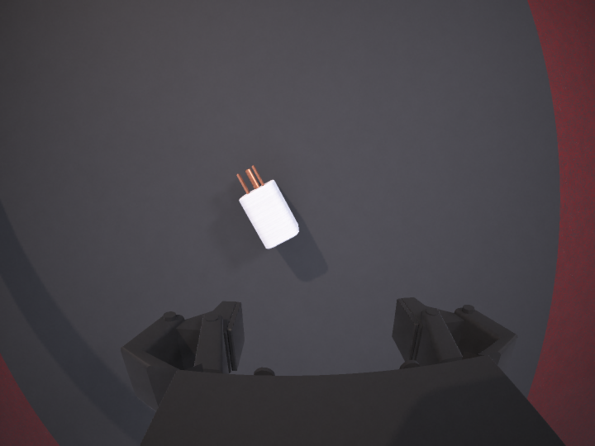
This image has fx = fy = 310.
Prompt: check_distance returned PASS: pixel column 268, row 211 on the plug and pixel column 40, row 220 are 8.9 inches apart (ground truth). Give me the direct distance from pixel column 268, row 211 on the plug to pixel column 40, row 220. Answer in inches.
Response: 8.9 inches

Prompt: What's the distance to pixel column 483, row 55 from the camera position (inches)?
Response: It's 7.9 inches away.

